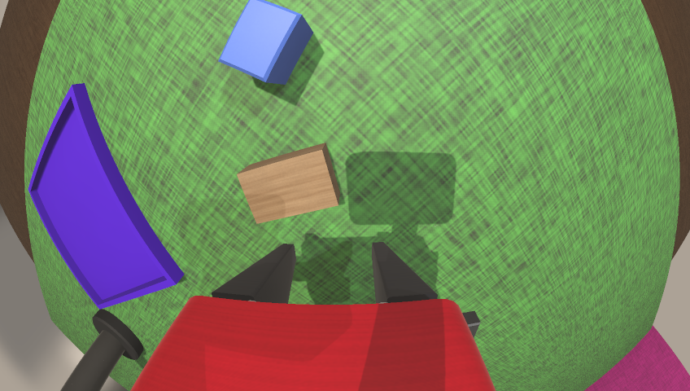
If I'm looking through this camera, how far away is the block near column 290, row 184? 12.5 cm
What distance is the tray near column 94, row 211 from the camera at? 15.5 cm
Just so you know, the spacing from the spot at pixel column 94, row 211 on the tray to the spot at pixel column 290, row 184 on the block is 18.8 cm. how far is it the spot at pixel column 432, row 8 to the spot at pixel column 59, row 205 34.8 cm
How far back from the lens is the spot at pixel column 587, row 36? 8.9 cm
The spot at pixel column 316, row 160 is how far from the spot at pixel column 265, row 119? 3.7 cm
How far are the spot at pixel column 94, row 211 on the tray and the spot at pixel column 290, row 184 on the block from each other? 18.8 cm
